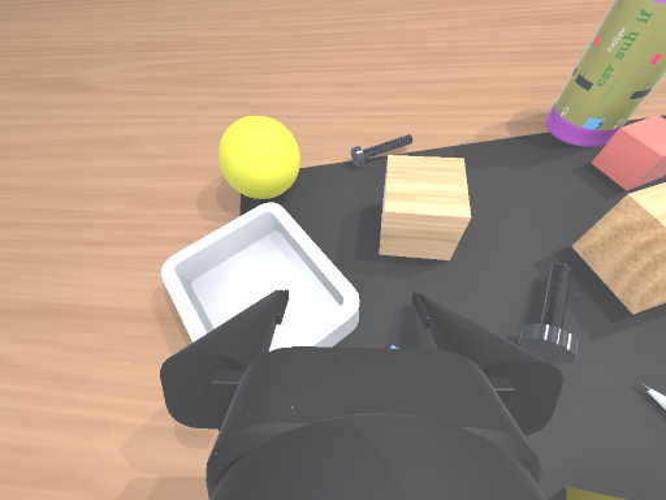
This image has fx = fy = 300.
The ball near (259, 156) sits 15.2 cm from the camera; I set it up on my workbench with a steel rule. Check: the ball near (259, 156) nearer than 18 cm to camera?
yes
